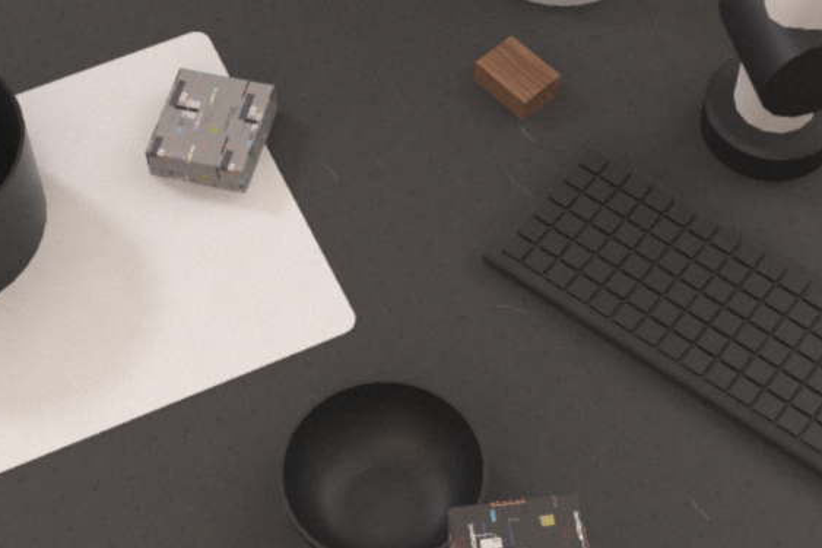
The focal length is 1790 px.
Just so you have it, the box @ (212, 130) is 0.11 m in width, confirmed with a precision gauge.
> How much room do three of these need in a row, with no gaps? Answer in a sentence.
That would be 0.33 m.
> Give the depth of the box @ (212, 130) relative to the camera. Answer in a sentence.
In camera coordinates, the box @ (212, 130) has a depth of 1.82 m.
